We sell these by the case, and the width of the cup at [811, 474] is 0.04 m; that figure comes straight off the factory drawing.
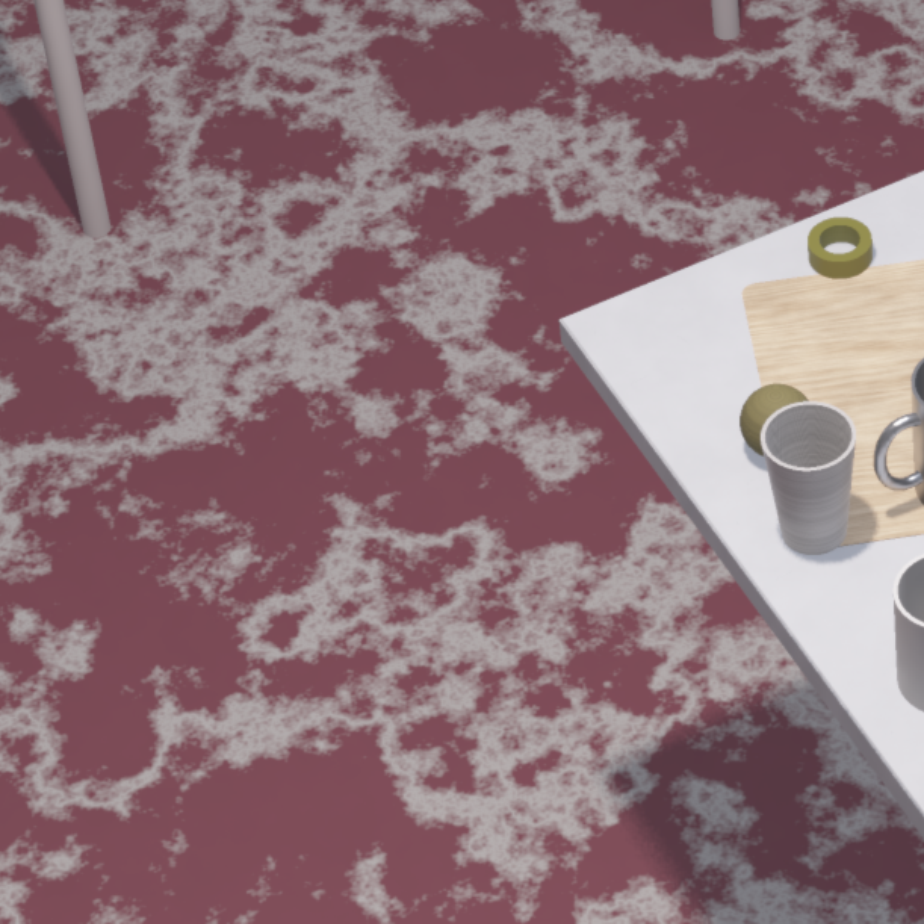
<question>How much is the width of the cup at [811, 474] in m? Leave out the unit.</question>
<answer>0.04</answer>
